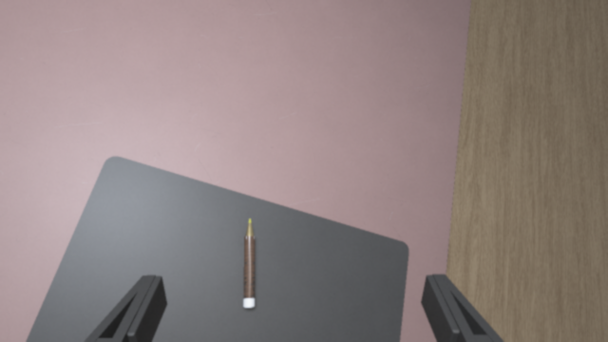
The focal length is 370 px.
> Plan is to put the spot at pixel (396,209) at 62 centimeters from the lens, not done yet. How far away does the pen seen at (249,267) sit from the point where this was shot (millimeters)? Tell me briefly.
Looks like 362 millimetres.
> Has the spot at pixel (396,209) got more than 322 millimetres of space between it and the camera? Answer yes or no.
Yes.
